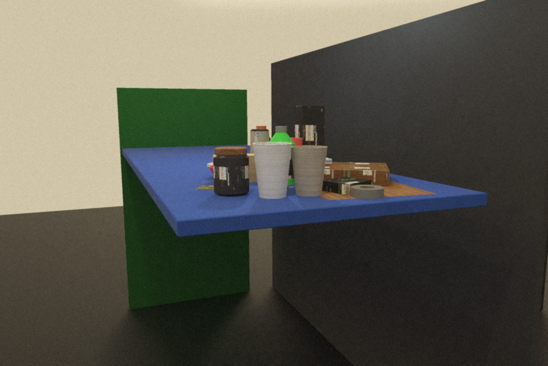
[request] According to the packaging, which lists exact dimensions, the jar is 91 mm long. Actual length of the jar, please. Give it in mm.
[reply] 91 mm
